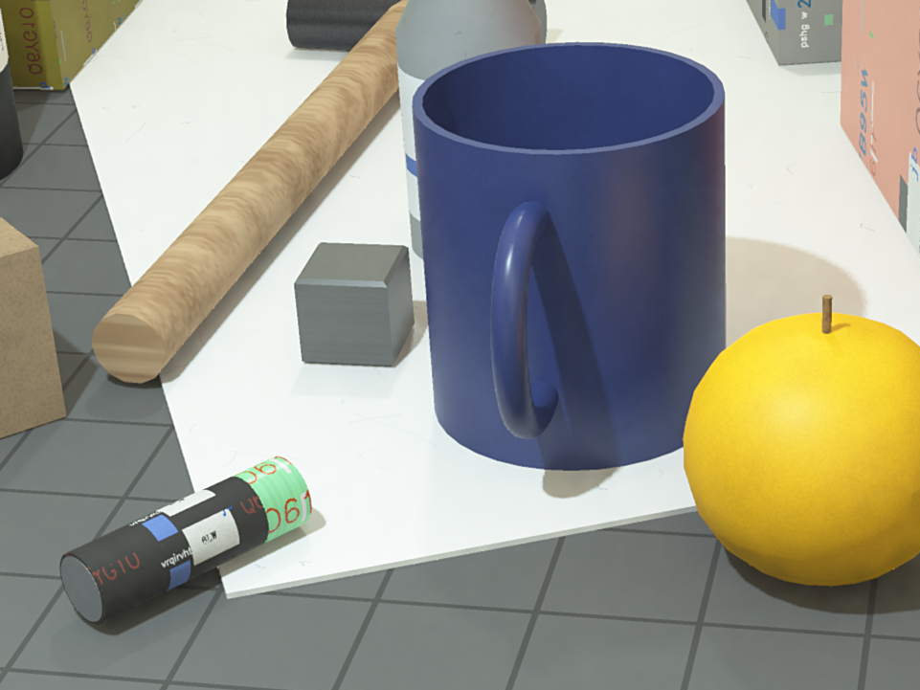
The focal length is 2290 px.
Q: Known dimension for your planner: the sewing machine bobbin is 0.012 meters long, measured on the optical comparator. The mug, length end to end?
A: 0.134 meters
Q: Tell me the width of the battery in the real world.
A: 0.021 meters
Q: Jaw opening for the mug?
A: 0.088 meters
